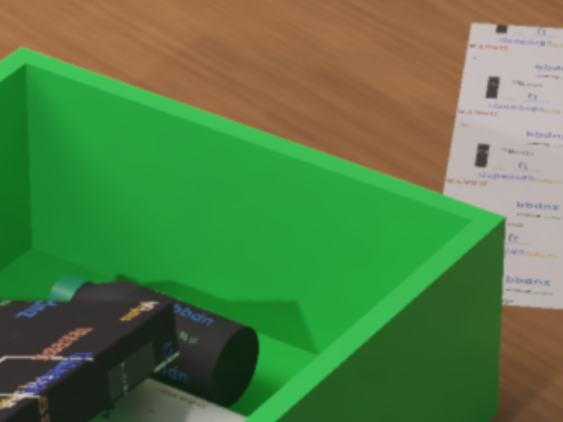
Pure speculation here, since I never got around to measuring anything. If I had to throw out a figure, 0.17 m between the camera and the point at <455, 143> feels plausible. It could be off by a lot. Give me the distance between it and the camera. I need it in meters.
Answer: 2.24
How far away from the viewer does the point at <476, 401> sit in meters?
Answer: 1.99
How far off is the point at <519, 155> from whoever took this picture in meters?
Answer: 2.23
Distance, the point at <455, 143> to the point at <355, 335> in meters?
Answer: 0.39
